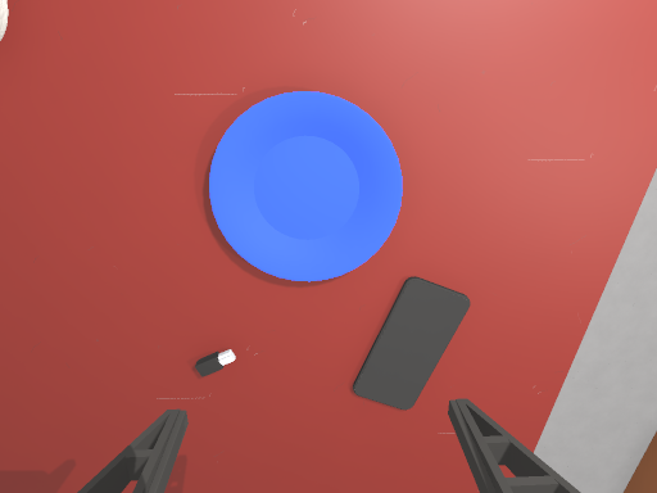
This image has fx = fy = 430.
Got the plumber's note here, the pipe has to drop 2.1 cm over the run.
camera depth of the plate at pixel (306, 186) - 41.3 cm
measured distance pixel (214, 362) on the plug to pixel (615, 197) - 44.2 cm
